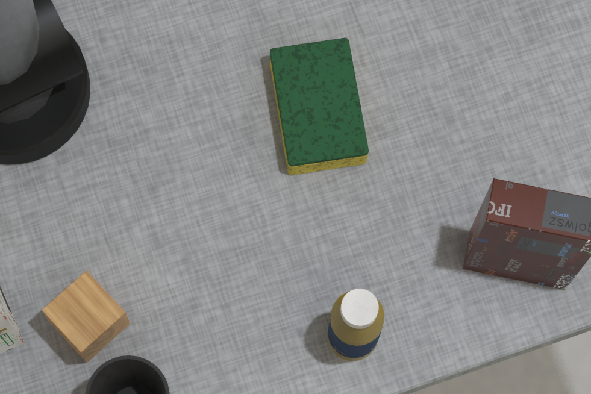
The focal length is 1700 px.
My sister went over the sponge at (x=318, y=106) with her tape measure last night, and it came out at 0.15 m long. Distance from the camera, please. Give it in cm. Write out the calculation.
Physical span = 15.0 cm (from the question)
Edge pixels: (308, 42), (329, 168)
Span in the image = √((329 - 308)² + (168 - 42)²) = 128 px
Distance from the camera = focal length × physical span / span in the image = 1700 × 15.0 / 128 = 199.2 cm
